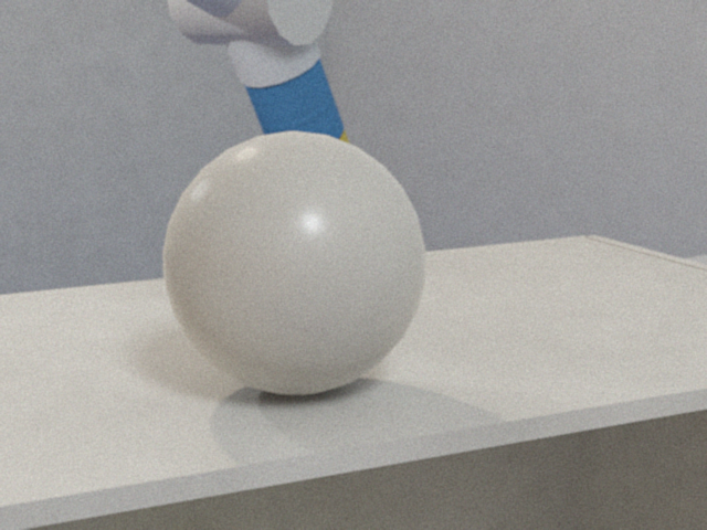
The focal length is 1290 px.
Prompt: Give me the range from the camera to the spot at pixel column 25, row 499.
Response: ~0.263 meters

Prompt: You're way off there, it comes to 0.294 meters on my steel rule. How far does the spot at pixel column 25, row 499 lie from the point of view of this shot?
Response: 0.294 meters

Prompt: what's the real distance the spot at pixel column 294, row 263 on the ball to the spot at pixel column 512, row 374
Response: ~0.091 meters

